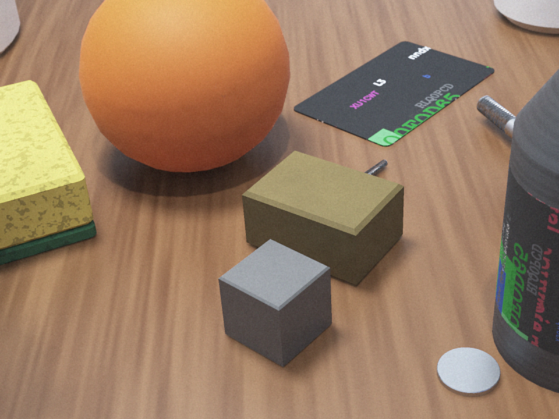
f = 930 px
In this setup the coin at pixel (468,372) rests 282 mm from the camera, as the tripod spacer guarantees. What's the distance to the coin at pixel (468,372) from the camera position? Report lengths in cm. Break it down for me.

Depth ≈ 28.2 cm (your figure)
There's nothing to calculate: the depth is 28.2 cm.
